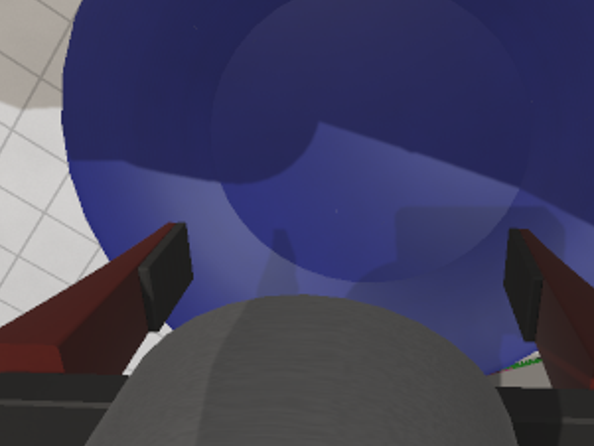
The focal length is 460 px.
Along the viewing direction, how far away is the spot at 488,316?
The distance between the lens and the spot at 488,316 is 18.7 centimetres.
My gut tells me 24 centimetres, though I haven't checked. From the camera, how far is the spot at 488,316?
Along the camera's viewing axis, the spot at 488,316 is 18.7 centimetres out.
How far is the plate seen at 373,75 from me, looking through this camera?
The distance between the lens and the plate seen at 373,75 is 15.4 centimetres.
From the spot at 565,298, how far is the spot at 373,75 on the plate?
In the real scene, the spot at 373,75 on the plate and the spot at 565,298 are separated by 9.9 centimetres, point to point.
